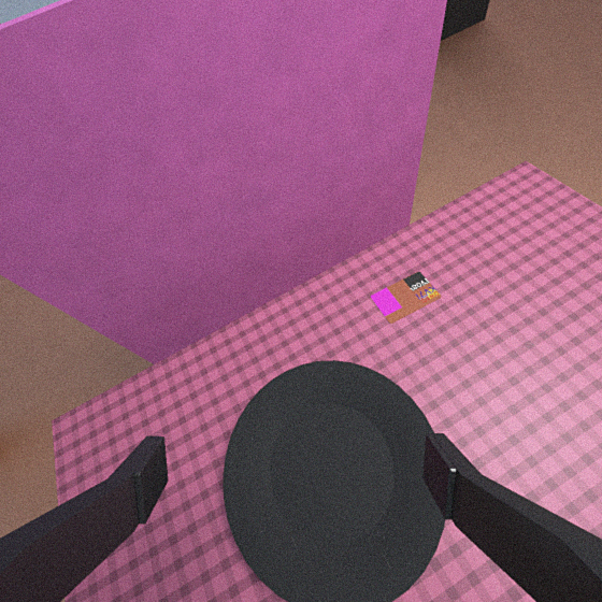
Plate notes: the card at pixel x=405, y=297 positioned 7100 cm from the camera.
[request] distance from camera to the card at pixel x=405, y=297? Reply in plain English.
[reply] It looks closer to 47.2 cm, so I'd double-check that 7100 cm.
